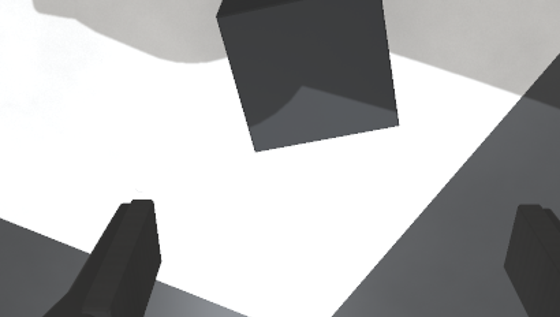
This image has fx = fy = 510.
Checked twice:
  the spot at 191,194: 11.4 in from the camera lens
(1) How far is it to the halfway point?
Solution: 5.7 in
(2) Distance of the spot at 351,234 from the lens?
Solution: 12 in
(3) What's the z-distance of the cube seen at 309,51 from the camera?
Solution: 7.1 in
